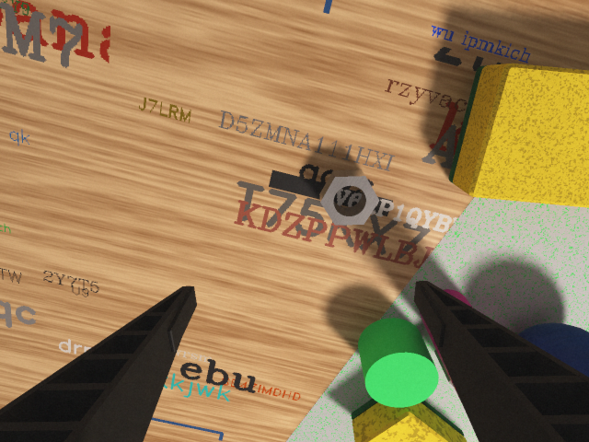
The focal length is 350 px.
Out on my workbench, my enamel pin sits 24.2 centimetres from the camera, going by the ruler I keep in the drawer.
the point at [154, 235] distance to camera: 25.2 centimetres
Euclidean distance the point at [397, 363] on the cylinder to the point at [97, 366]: 20.9 centimetres
